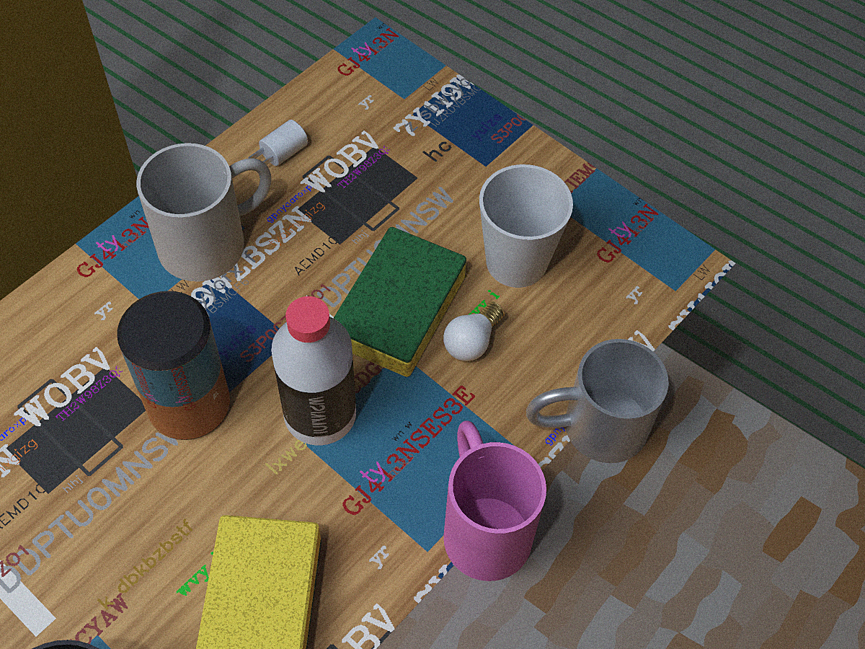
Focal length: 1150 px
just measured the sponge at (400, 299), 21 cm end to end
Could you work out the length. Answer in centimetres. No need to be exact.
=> 21 cm
